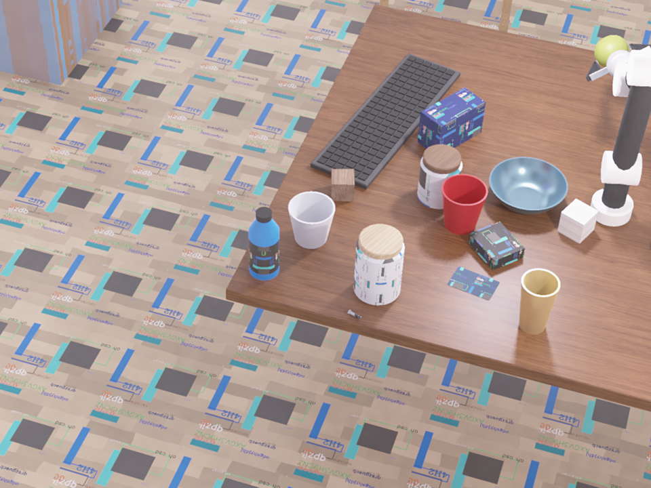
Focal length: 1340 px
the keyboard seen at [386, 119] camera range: 2.8 m.
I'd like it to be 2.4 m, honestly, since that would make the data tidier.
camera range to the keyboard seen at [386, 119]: 2.8 m.
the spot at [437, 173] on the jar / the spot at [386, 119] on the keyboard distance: 0.3 m.
